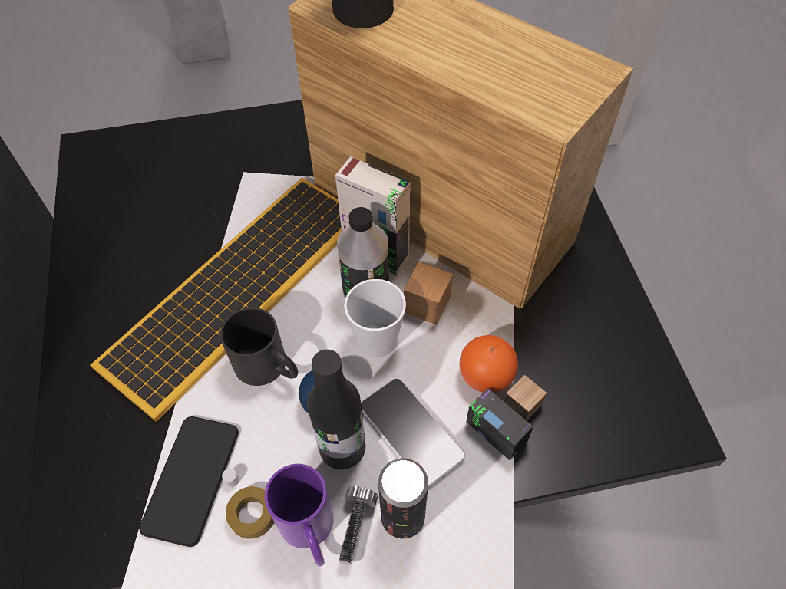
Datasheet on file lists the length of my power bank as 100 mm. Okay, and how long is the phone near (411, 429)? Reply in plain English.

The span of the phone near (411, 429) along its longest direction is 143 mm.

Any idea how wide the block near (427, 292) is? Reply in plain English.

The span of the block near (427, 292) from edge to edge is 65 mm.

